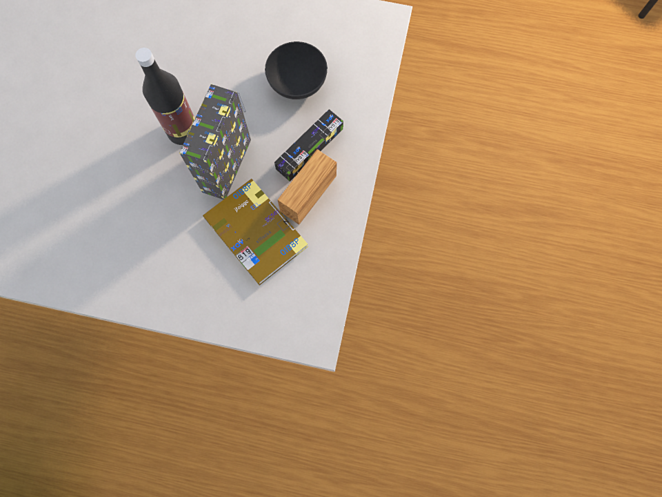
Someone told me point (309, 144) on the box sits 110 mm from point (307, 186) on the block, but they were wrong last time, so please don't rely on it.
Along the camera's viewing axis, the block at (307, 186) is 1251 mm out.
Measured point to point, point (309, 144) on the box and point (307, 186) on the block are 123 mm apart.
